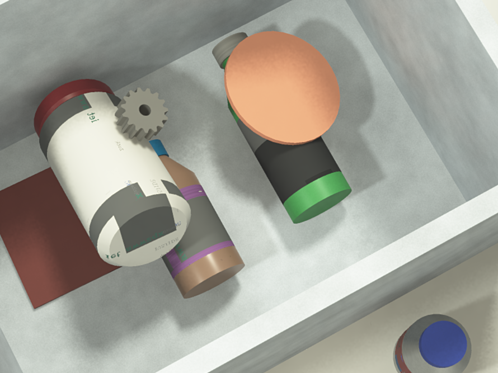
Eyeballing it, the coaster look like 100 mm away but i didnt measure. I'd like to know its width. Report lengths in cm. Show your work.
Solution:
Distance from the camera: about 80.8 cm
Endpoints: (238, 44), (325, 131)
Apparent size = sqrt((325 - 238)^2 + (131 - 44)^2) = 123 px
Focal length: about 1110 px
True size = distance from the camera * apparent size / focal length = 80.8 * 123 / 1110 = 9.0 cm
